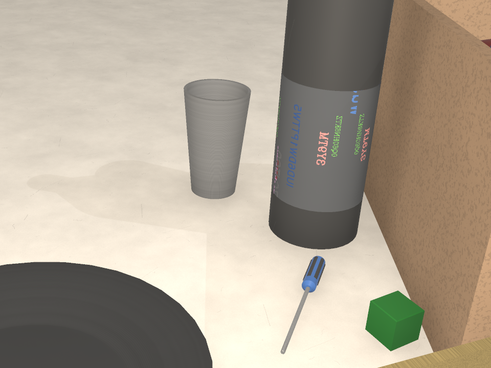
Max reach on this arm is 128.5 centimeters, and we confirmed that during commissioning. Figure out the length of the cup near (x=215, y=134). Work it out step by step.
Depth: about 69.3 cm
Edges: (216, 79), (225, 197)
Apparent size = sqrt((225 - 216)^2 + (197 - 79)^2) = 118 px
Focal length: about 660 px
Physical size = depth * apparent size / focal length = 69.3 * 118 / 660 = 12.4 cm
